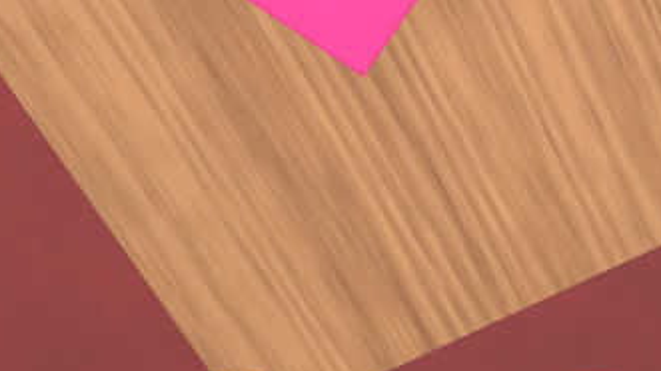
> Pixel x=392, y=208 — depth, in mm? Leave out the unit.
276
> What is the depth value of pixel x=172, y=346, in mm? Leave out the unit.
306
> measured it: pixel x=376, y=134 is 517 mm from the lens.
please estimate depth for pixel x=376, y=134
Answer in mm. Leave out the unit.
517
